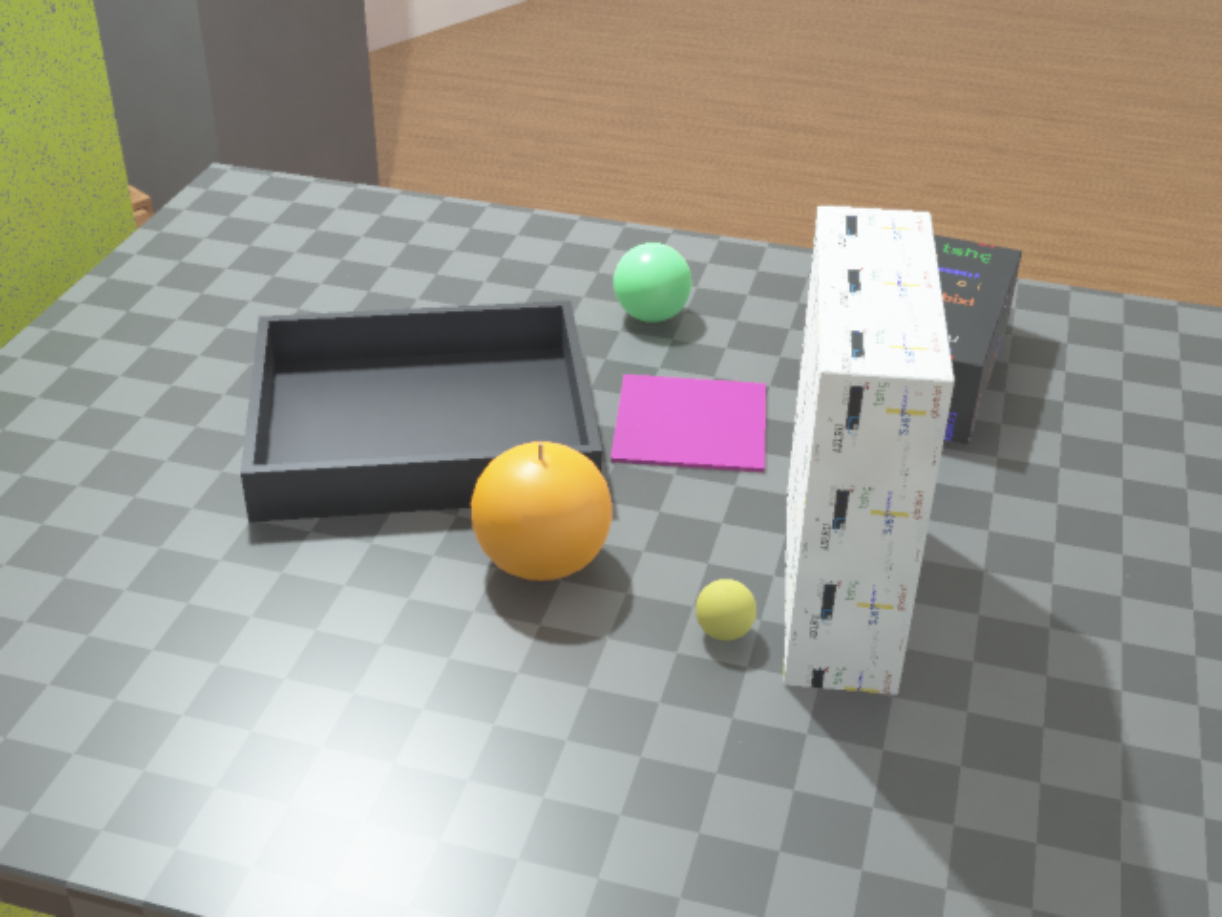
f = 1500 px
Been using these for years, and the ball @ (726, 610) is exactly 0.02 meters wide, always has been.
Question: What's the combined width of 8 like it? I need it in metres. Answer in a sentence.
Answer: Going by the figure you gave, it's 0.16 meters.

